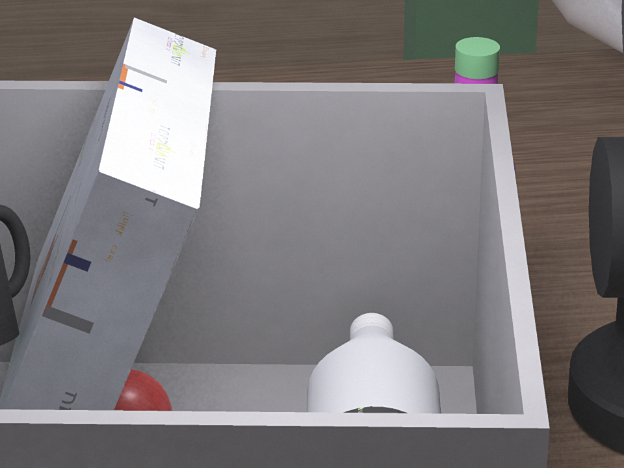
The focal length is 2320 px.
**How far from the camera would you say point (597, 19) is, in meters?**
Close to 1.99 metres.

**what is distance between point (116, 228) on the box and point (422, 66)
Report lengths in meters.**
About 0.85 metres, straight-line.

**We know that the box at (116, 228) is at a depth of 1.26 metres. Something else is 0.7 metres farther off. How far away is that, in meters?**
It works out to 1.96 metres.

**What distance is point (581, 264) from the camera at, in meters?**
That's 1.77 metres.

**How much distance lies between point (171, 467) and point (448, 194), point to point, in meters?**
Straight line: 0.42 metres.

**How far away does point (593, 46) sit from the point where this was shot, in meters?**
The camera is 3.98 metres from point (593, 46).

